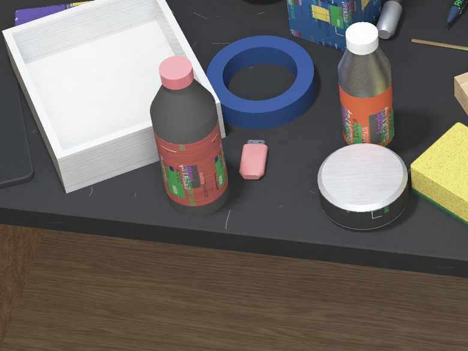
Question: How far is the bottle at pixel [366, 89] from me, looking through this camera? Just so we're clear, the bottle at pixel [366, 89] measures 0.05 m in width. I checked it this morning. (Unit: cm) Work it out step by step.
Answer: Physical size = 5.0 cm (your figure)
Opposite edges: (339, 88), (391, 85)
Size in the image = sqrt((391 - 339)^2 + (88 - 85)^2) = 52 px
Focal length ≈ 1710 px
Distance = focal length * physical size / size in the image = 1710 * 5.0 / 52 = 164.4 cm
